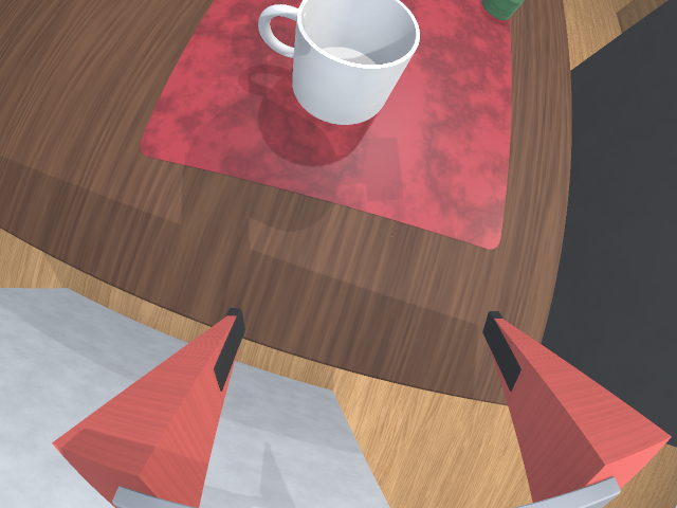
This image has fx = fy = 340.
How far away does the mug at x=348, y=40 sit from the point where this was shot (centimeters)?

The depth is 28 cm.

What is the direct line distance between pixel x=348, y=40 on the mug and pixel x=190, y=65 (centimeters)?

My estimate is 15.4 cm.

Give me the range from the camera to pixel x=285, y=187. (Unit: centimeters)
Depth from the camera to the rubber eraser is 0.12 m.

Its depth is about 27.4 cm.

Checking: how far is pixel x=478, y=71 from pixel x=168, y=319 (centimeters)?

Roughly 116.2 cm.

